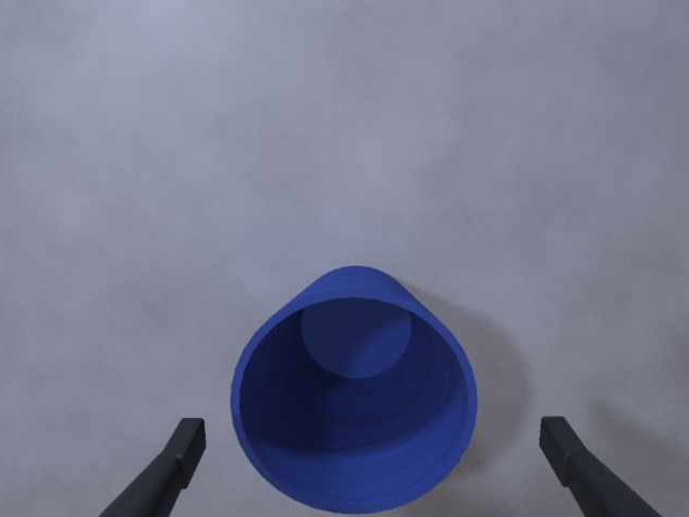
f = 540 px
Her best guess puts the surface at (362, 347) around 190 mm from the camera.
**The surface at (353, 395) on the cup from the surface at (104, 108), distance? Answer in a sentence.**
The straight-line distance between the surface at (353, 395) on the cup and the surface at (104, 108) is 170 mm.

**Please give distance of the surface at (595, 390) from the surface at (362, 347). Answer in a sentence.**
A string stretched from the surface at (595, 390) to the surface at (362, 347) would measure 117 mm.

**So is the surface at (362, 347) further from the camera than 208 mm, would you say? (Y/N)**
Y

